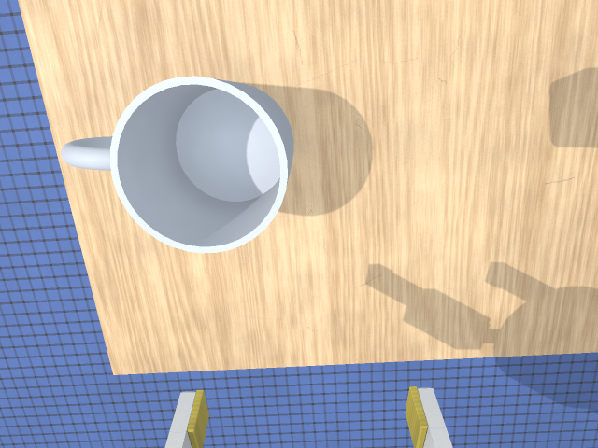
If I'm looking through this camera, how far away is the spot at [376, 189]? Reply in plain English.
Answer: It's 24.9 centimeters away.
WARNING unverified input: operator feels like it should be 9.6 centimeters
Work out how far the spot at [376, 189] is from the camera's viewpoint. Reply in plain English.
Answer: The camera is 24.9 centimeters from the spot at [376, 189].
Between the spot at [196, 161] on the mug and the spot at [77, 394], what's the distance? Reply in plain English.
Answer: The distance is about 20.6 centimeters.
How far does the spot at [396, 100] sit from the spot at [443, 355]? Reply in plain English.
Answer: Roughly 17.9 centimeters in a straight line.
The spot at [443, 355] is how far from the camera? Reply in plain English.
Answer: It's roughly 28.5 centimeters from the lens.
